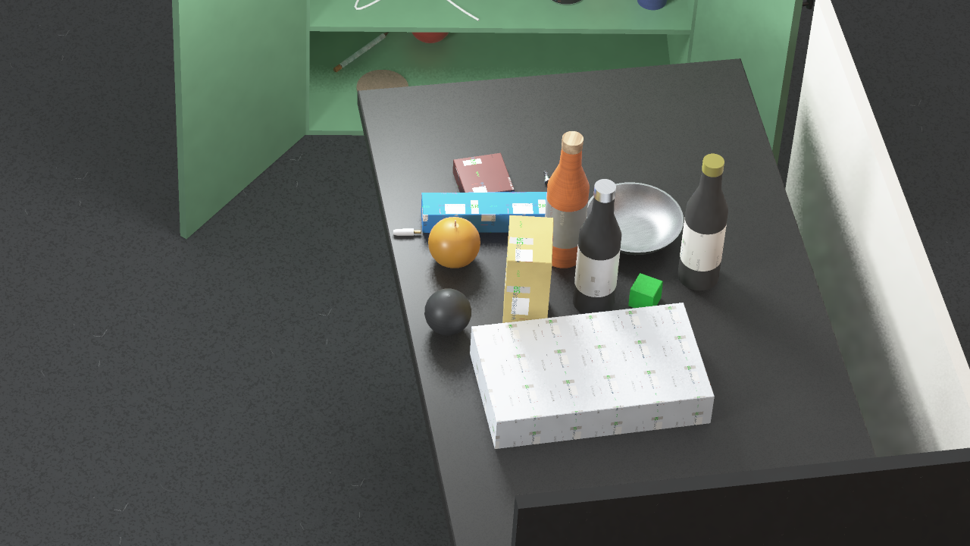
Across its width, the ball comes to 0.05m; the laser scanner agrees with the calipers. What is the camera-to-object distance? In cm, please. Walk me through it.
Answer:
Physical size = 5.0 cm, as given
Edges: (424, 312), (470, 312)
Size in pixels = 470 - 424 = 46 px
Focal length: about 3130 px
Depth = focal length * physical size / size in pixels = 3130 * 5.0 / 46 = 340.2 cm
